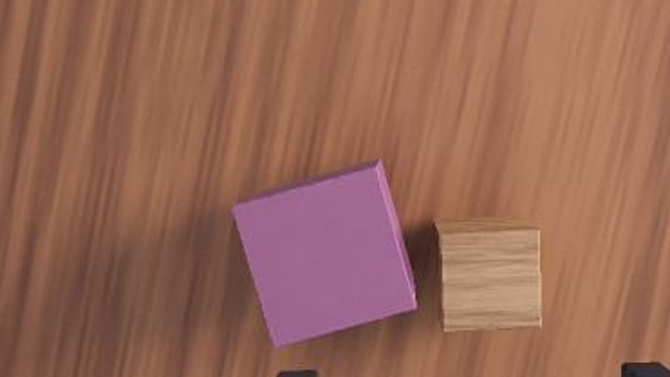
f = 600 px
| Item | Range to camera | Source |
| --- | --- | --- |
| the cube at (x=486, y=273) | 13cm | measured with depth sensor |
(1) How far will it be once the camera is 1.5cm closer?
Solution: 11.5cm
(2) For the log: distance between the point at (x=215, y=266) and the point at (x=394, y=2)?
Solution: 8.1cm
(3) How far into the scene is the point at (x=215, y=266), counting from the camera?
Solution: 15.9cm
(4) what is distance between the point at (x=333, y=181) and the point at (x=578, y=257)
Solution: 7.1cm
